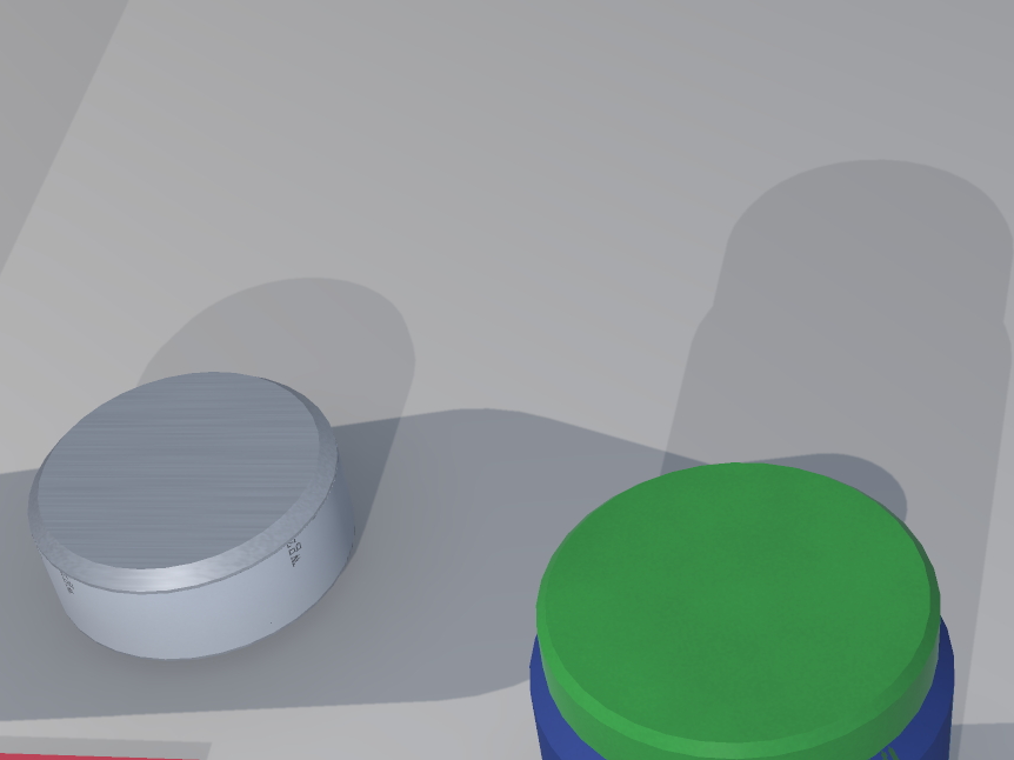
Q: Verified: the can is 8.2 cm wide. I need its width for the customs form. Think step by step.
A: Actual size = 8.2 cm (from the question)
So the width is 8.2 cm.
